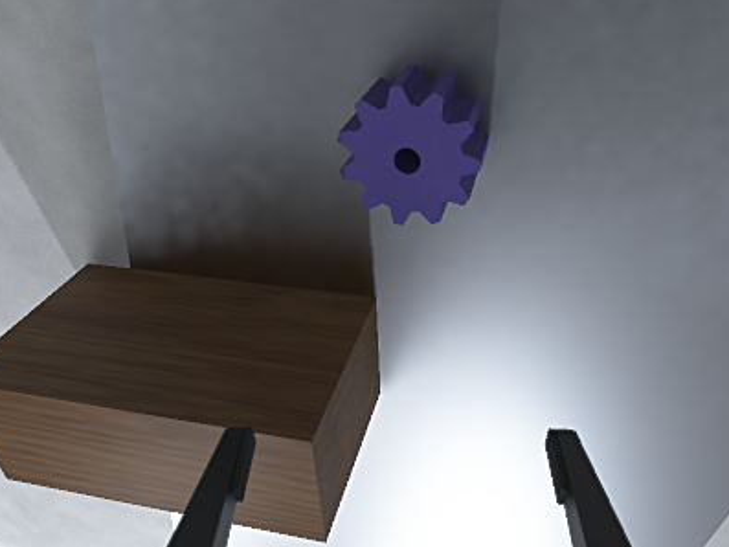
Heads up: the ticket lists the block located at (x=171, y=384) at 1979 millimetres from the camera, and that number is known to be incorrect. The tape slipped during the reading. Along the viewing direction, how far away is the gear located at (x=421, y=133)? It's about 182 millimetres away.
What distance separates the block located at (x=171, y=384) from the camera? 210 millimetres from the camera.
